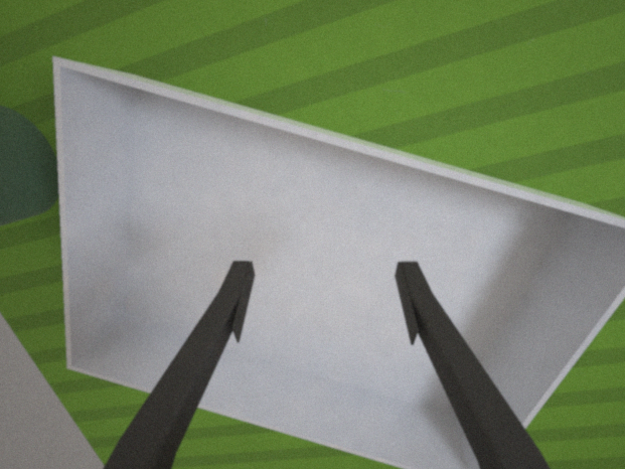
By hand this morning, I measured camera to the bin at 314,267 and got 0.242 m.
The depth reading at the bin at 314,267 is 0.242 m.
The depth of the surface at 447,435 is 0.256 m.
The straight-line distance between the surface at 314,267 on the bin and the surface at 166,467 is 0.169 m.
